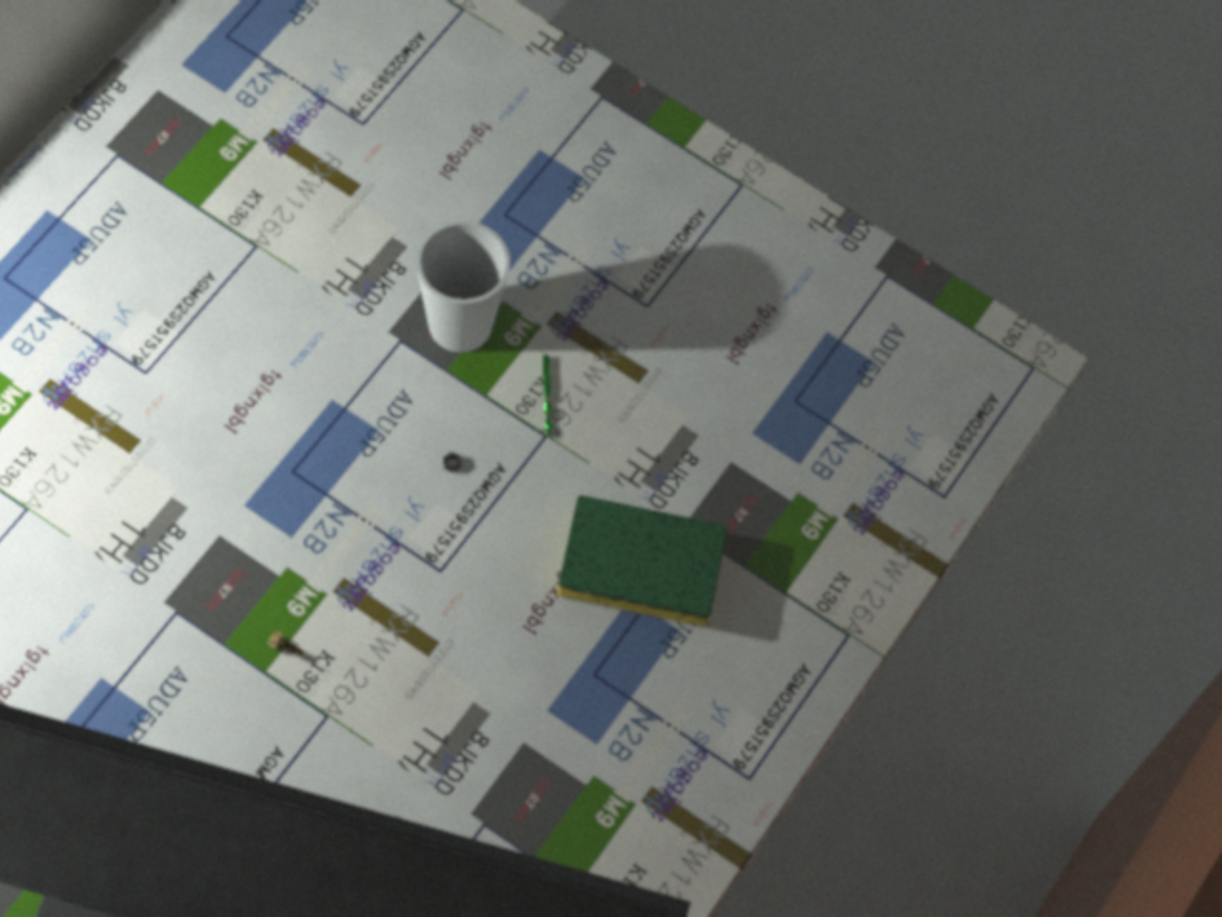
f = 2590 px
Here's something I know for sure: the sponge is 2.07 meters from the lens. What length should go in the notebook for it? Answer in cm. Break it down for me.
Depth ≈ 207.0 cm (from the question)
Edges: (568, 545), (717, 576)
Size in the image = √((717 - 568)² + (576 - 545)²) = 152 px
Real size = depth × size in the image / focal length = 207.0 × 152 / 2590 = 12.1 cm
